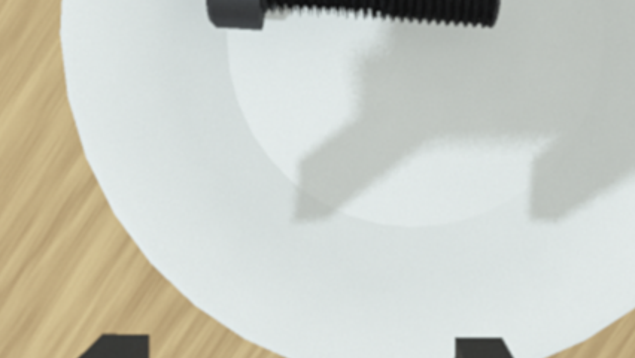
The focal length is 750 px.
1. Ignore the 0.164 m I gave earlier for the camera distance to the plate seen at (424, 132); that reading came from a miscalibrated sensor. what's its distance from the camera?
About 0.226 m.
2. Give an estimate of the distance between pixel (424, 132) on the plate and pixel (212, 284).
About 0.077 m.
